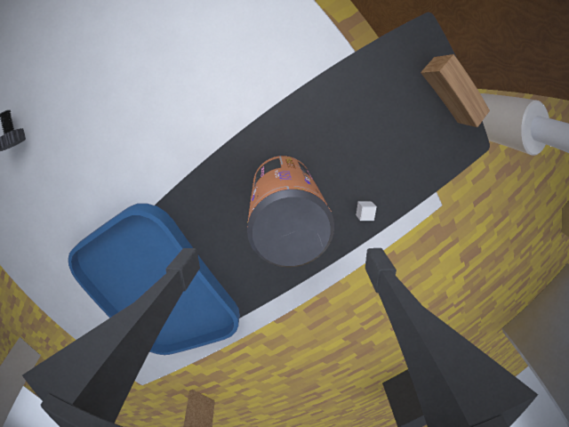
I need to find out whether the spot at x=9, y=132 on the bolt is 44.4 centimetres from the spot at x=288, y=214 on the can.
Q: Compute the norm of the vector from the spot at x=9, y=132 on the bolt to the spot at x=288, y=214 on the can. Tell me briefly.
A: Estimated: 38.5 centimetres.
